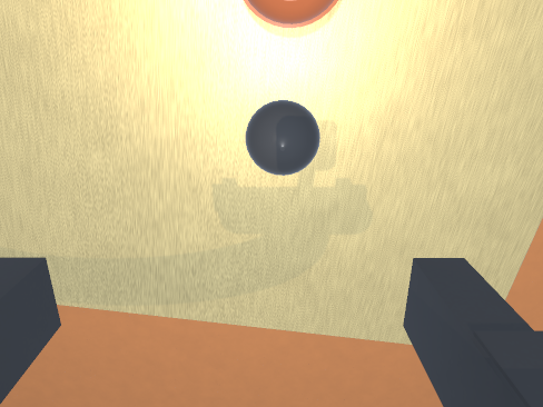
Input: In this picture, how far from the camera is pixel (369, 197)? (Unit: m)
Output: 0.419 metres
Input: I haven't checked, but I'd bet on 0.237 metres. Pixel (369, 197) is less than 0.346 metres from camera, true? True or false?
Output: False
